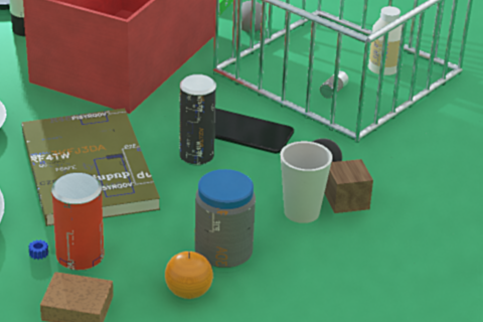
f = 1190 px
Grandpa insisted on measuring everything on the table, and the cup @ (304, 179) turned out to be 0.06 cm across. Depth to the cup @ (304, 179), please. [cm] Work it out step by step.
0.06 cm can't be right, so I'll go by the picture.
Actual size ≈ 5.9 cm
Opposite edges: (283, 182), (326, 182)
Apparent size = 326 - 283 = 43 px
Depth = focal length · actual size / apparent size = 1190 · 5.9 / 43 = 163.3 cm
